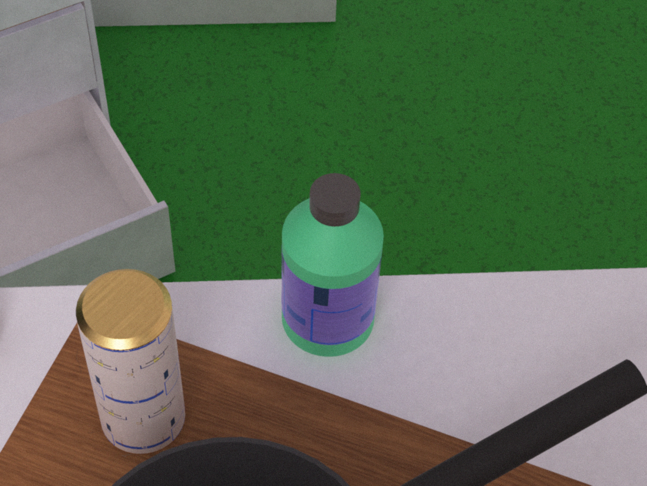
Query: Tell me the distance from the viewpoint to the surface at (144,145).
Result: 198.4 centimeters
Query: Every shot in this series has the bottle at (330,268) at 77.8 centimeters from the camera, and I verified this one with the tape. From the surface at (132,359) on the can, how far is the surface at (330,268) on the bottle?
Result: 13.6 centimeters
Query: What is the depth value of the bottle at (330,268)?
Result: 77.8 centimeters
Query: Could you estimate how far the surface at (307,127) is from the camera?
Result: 201.4 centimeters
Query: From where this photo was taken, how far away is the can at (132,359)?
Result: 71.3 centimeters
